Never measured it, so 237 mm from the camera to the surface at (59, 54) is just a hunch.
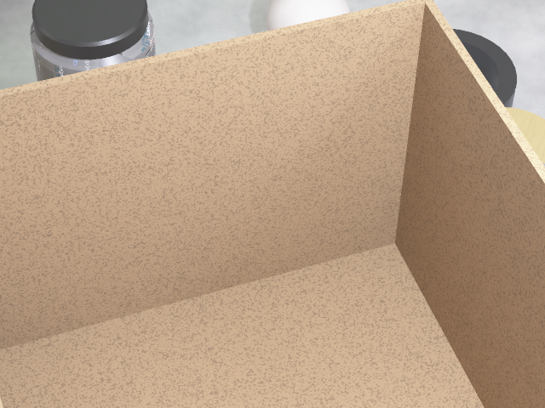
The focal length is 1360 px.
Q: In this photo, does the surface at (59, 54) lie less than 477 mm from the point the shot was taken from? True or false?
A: False.
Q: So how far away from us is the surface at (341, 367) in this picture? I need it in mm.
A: 879 mm.
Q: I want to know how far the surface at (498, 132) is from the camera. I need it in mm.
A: 734 mm.
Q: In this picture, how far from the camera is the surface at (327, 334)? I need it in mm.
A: 897 mm.
